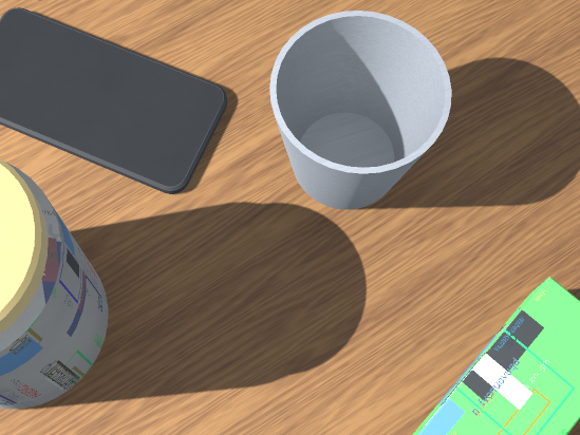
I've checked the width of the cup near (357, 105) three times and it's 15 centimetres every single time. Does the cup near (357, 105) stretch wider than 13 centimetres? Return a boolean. True
